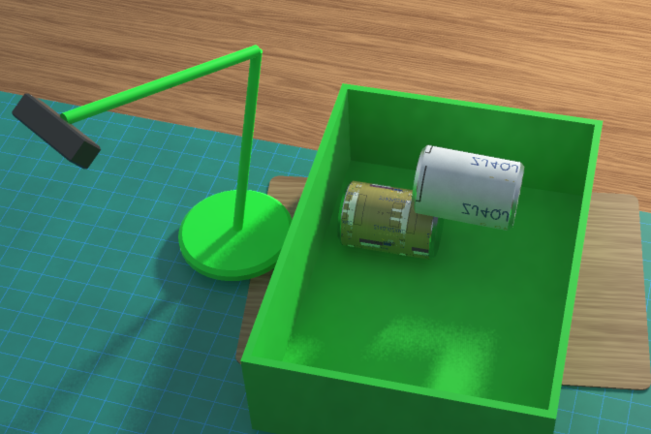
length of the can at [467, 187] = 0.4 ft
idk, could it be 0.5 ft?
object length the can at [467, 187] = 0.4 ft
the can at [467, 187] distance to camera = 4.2 ft
